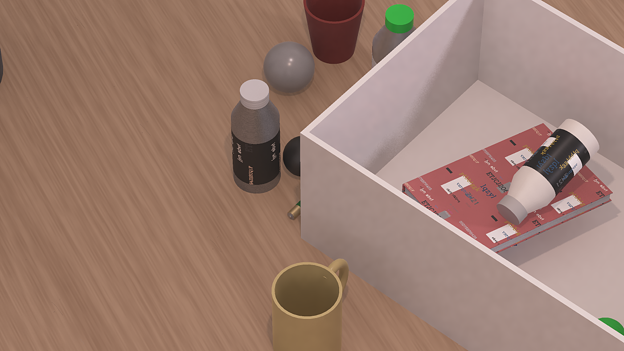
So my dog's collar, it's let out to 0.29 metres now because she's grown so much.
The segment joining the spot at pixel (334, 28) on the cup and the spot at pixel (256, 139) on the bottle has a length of 0.2 metres.
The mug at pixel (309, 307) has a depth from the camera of 2.33 metres.
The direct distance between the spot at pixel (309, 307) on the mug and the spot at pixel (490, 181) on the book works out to 0.23 metres.
